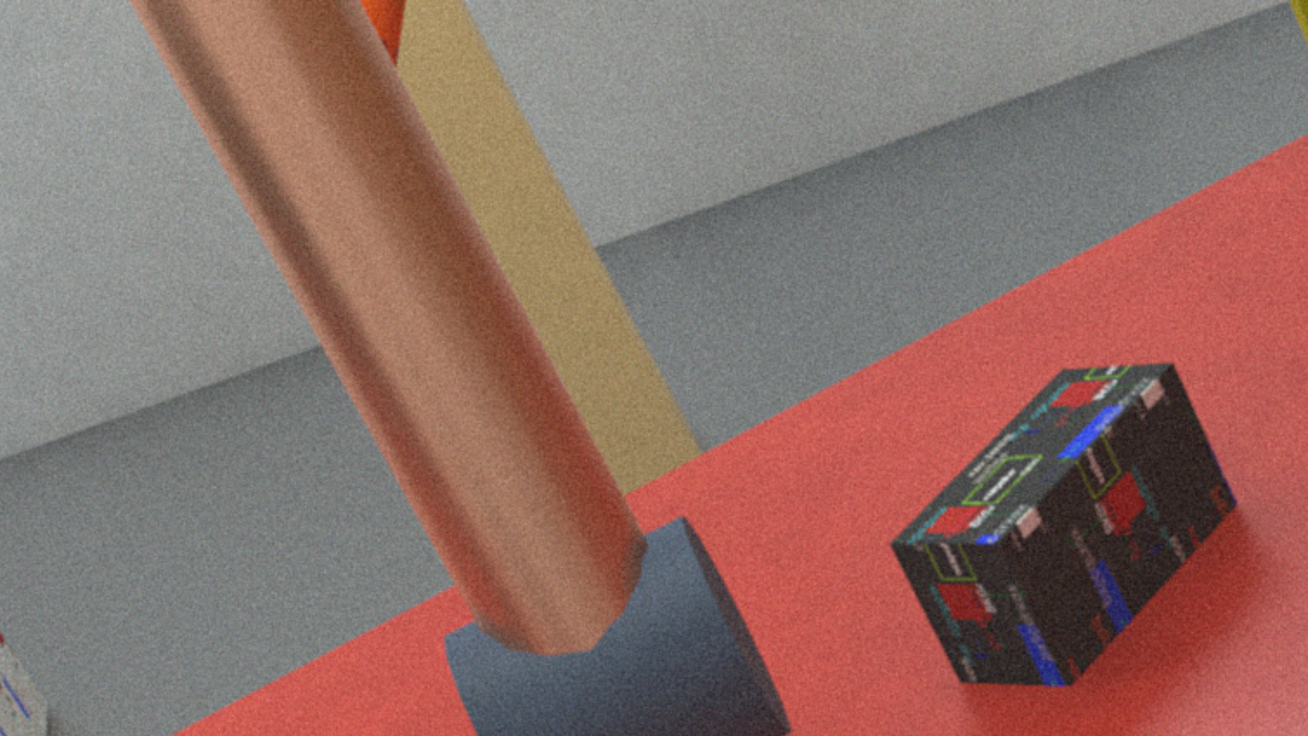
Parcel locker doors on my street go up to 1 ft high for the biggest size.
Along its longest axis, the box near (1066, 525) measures 0.5 ft.
